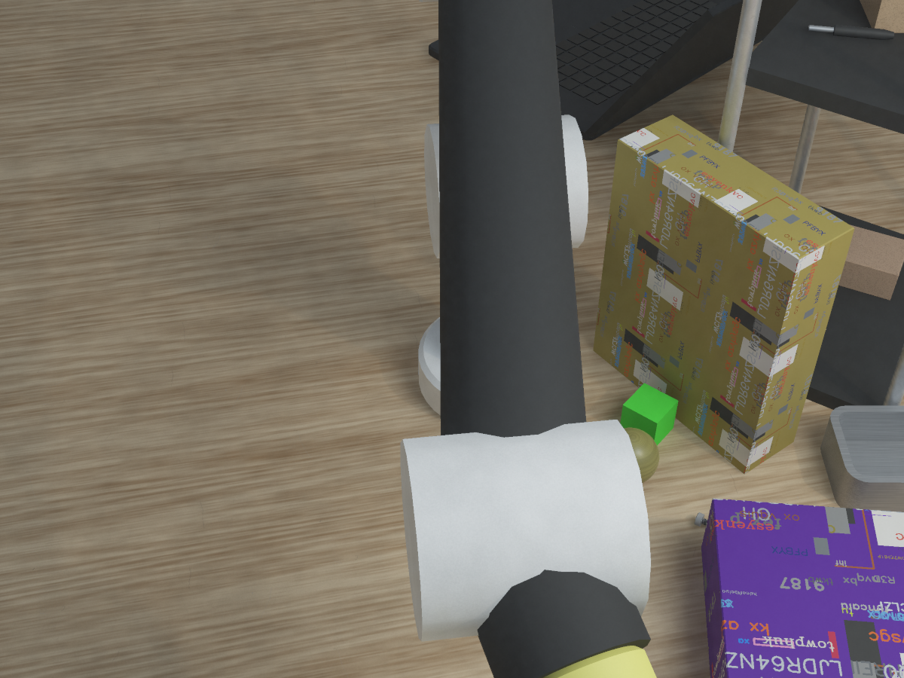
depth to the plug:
88.5 cm
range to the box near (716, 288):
88 cm
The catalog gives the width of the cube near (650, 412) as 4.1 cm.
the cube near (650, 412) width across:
4.1 cm
